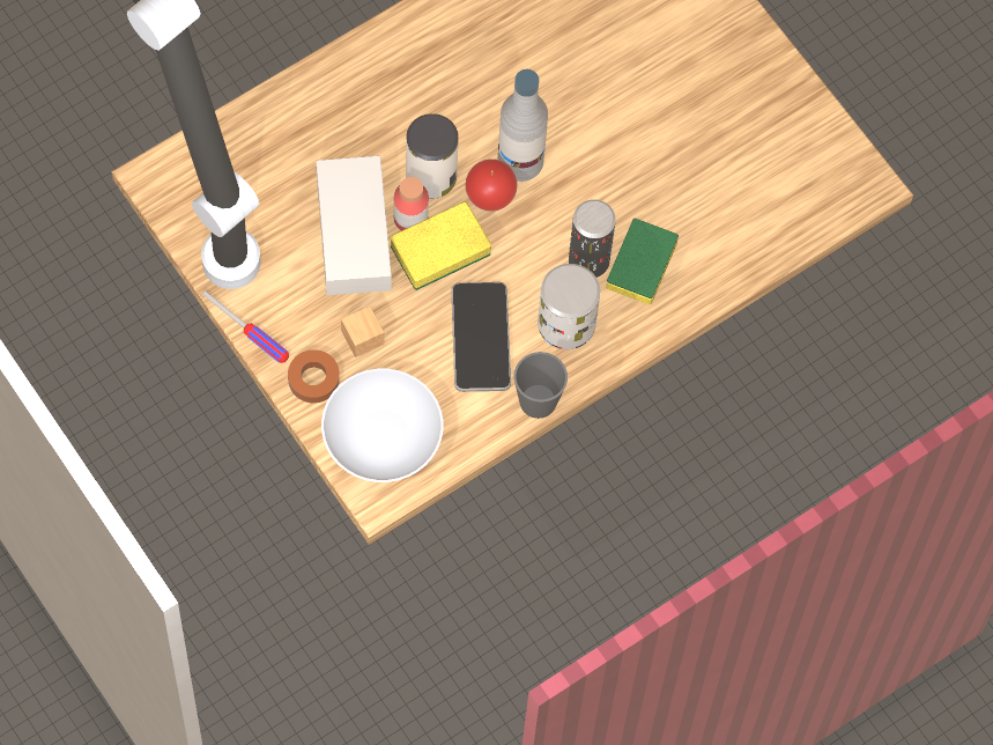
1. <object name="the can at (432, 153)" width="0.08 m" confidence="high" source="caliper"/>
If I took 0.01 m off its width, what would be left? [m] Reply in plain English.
That comes to 0.07 m.
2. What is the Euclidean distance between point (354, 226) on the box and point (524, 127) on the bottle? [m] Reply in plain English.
0.31 m
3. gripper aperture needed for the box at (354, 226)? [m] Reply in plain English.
0.1 m
